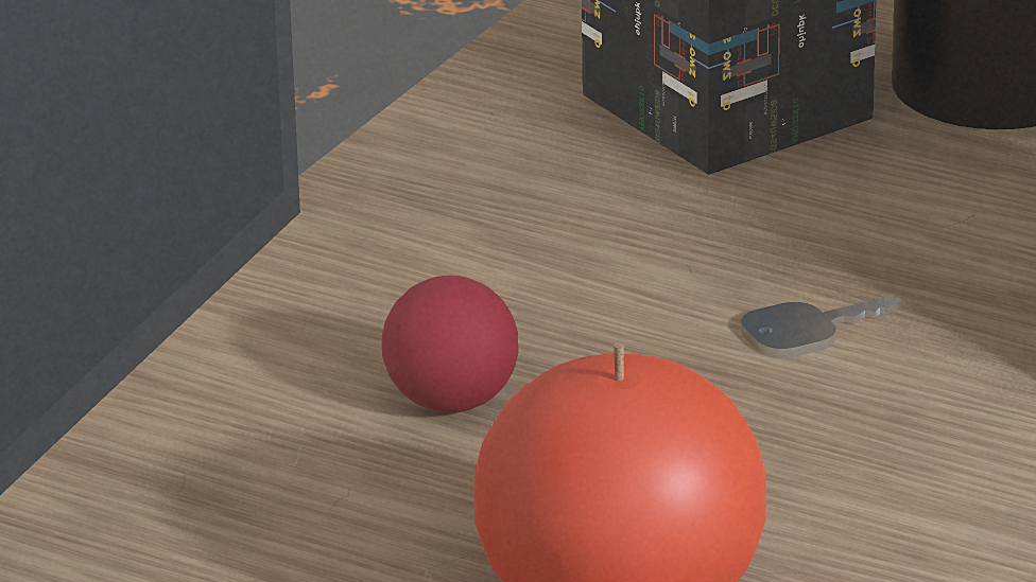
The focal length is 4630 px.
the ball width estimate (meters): 0.04
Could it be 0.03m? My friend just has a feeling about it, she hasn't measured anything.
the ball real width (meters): 0.04
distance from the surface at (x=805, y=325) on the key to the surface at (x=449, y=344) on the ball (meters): 0.12
